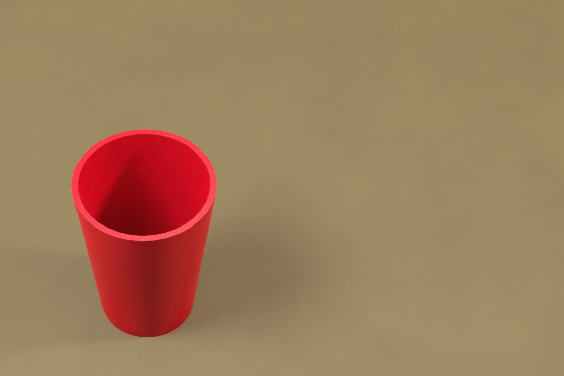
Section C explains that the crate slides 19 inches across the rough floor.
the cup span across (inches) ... 2.5
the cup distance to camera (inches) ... 29.5
